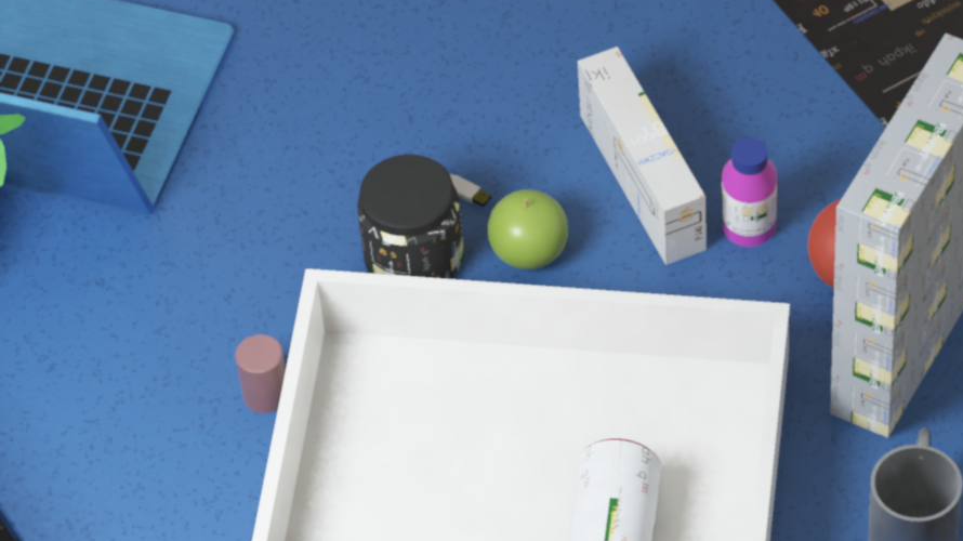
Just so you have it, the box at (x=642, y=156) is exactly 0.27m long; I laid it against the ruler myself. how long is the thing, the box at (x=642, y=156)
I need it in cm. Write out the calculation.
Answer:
True size = 27.0 cm, as given
No estimate is needed, so the answer is 27.0 cm.
